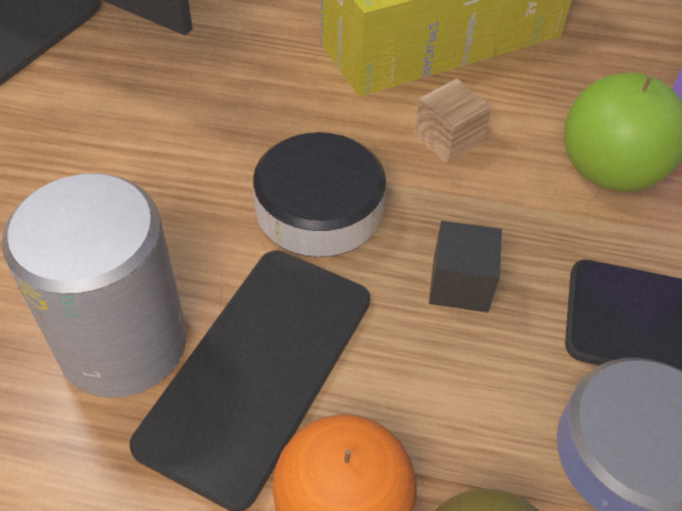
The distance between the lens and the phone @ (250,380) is 436 mm.
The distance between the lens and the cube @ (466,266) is 453 mm.
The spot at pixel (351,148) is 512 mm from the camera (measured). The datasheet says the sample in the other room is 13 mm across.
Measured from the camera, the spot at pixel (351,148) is 512 mm away.
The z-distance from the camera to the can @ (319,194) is 487 mm.
